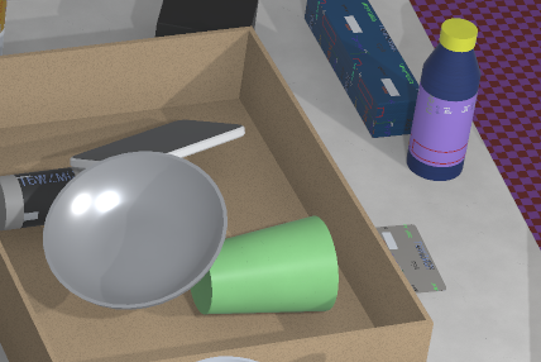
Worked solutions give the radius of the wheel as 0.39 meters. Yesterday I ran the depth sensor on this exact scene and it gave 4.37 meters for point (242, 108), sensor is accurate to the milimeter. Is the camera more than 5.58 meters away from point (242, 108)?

no

